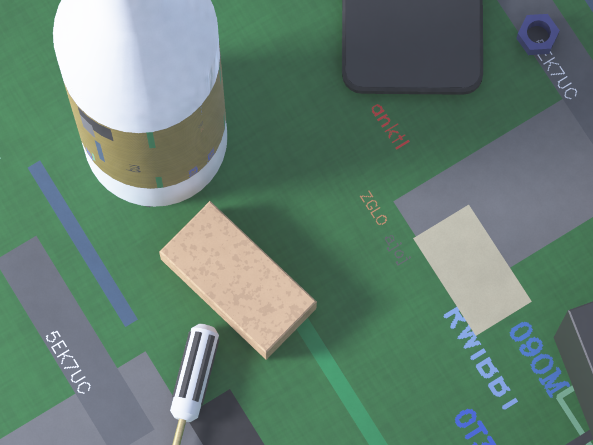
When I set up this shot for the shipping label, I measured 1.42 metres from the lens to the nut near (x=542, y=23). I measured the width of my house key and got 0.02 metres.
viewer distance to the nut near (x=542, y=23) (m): 1.42
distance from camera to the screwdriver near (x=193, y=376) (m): 1.37
